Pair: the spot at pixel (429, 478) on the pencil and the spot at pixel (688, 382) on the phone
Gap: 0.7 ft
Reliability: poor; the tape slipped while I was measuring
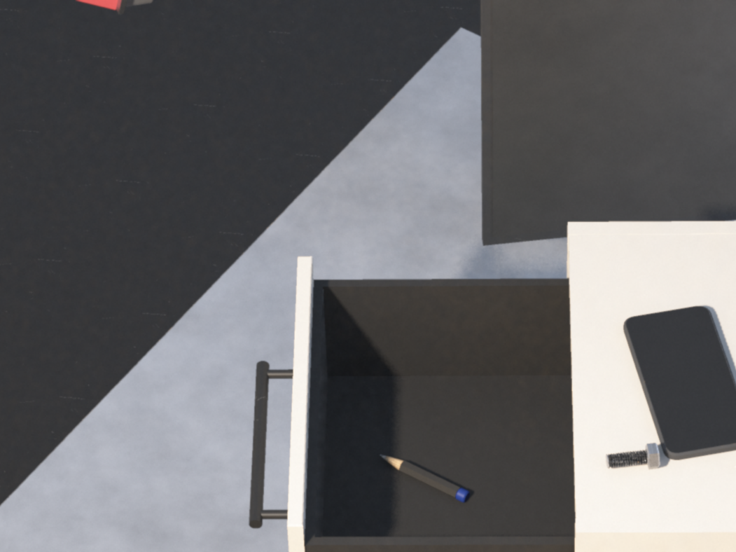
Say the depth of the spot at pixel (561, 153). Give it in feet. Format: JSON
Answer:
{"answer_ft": 11}
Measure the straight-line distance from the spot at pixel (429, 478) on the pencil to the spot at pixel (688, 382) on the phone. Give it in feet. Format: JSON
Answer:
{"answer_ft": 0.9}
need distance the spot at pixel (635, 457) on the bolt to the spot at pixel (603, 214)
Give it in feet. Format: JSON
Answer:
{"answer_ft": 1.6}
